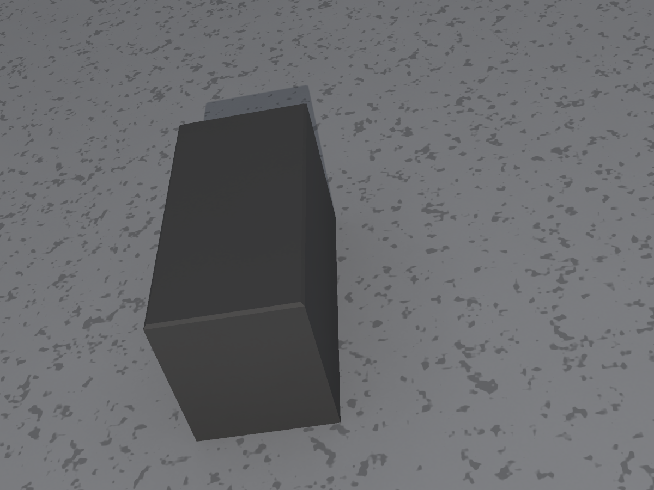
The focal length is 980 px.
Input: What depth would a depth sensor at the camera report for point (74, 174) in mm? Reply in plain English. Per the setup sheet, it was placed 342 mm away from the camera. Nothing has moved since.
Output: The z-distance from the camera to point (74, 174) is 342 mm.
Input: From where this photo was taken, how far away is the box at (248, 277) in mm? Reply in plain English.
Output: The camera sees the box at (248, 277) at a depth of 220 mm.
